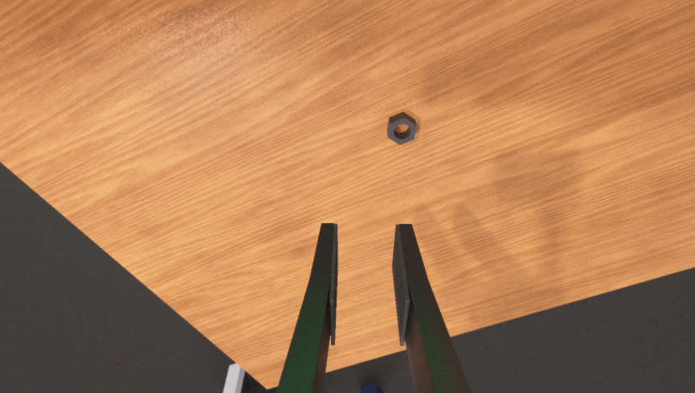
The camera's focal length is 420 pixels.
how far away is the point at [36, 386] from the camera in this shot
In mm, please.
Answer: About 1708 millimetres.
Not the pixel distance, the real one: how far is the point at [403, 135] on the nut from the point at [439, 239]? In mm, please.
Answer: About 97 millimetres.
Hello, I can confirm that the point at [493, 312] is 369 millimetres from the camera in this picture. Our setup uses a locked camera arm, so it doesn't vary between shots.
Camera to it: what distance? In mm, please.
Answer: 369 millimetres.
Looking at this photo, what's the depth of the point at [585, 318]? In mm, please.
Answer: About 1458 millimetres.
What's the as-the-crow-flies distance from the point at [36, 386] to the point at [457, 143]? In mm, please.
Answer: About 2115 millimetres.
